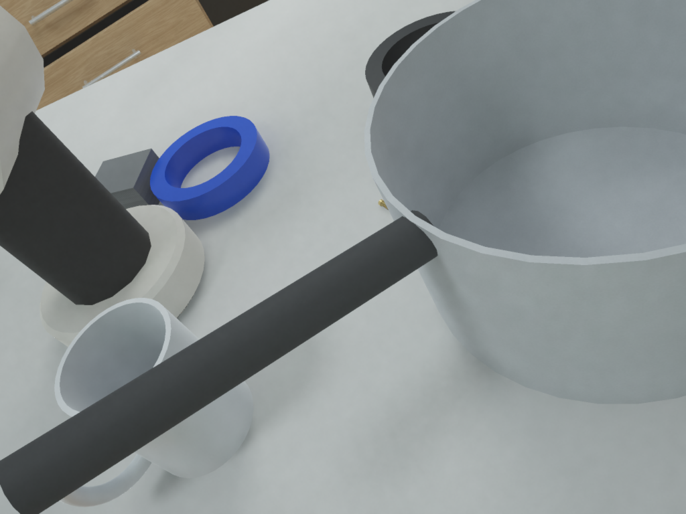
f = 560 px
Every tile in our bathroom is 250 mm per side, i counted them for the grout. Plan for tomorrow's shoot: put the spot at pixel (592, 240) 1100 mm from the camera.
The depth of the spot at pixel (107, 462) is 185 mm.
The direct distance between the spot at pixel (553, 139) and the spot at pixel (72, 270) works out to 332 mm.
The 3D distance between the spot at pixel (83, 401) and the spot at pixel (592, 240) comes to 291 mm.
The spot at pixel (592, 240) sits 316 mm from the camera.
